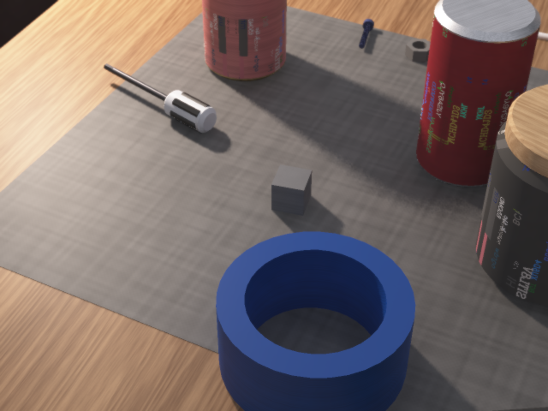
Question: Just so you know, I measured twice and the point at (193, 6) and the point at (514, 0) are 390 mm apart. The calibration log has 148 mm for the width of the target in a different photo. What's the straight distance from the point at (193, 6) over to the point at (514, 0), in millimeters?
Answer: 390 mm

